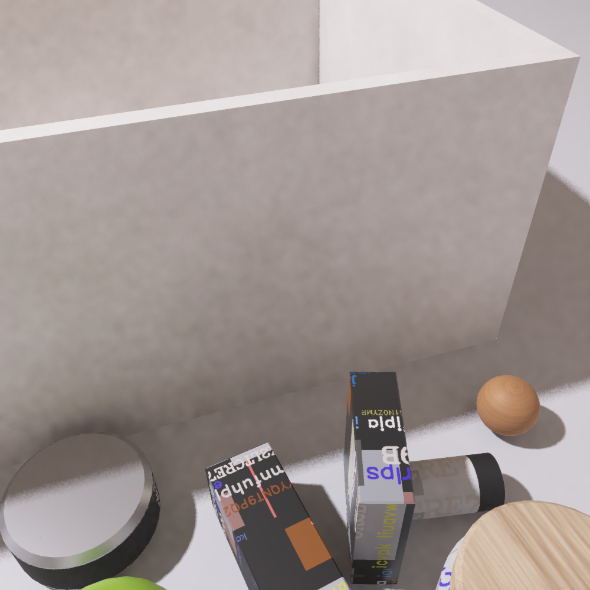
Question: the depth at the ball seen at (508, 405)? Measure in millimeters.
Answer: 382 mm

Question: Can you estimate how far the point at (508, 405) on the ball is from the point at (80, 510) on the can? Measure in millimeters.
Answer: 263 mm

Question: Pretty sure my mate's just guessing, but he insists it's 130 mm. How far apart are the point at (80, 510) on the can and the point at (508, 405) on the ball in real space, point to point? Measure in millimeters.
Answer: 263 mm

